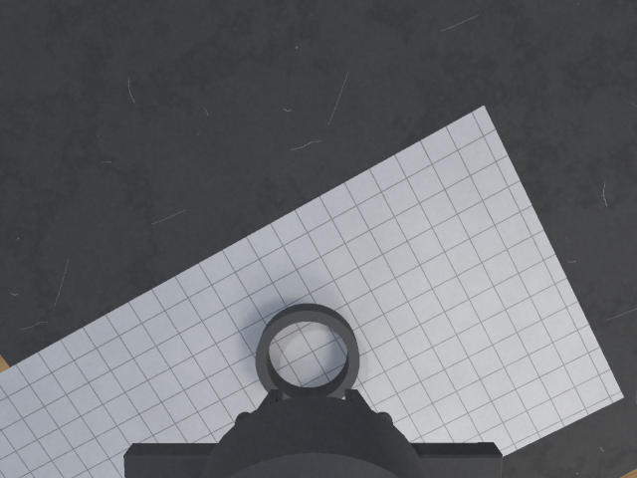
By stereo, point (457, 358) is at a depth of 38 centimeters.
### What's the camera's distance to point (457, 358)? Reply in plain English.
No need to estimate: it's 38 centimeters.

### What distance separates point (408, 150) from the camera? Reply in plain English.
It's 35.5 centimeters away.

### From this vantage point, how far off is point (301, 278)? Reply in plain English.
37 centimeters from the camera.

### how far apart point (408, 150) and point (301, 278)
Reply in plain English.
14.9 centimeters

